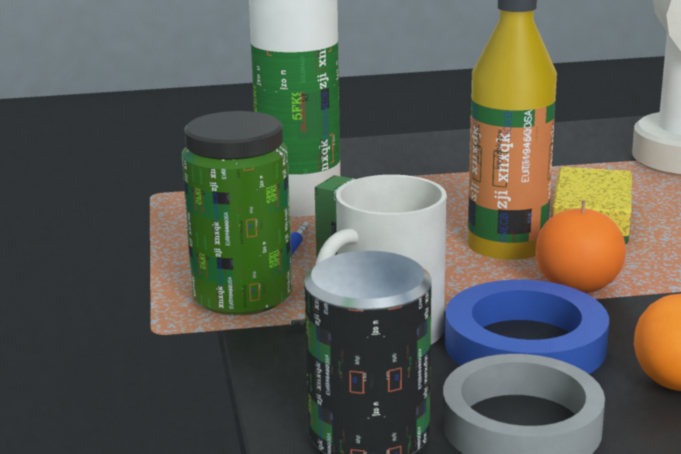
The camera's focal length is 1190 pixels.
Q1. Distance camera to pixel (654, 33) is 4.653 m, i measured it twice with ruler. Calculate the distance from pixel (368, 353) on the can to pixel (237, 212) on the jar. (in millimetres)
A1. 215 millimeters

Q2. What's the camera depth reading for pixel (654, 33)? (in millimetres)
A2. 4653 millimeters

